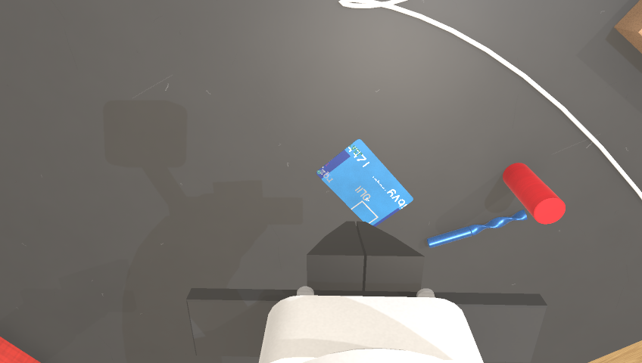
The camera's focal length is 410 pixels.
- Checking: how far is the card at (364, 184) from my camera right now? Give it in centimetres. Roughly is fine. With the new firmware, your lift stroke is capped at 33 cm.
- 40 cm
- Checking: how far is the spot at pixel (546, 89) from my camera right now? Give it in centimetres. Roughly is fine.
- 36 cm
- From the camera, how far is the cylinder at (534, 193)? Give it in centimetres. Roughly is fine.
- 34 cm
